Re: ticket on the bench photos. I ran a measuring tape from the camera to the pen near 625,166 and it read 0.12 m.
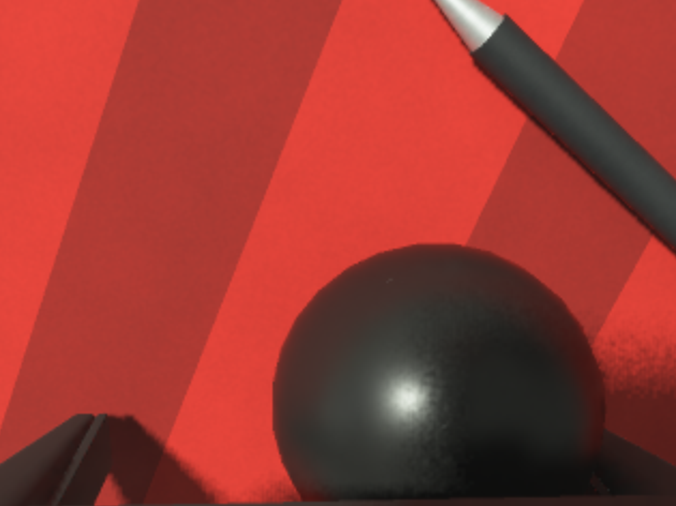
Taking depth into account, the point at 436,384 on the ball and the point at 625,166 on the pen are 0.06 m apart.
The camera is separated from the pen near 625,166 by 0.12 m.
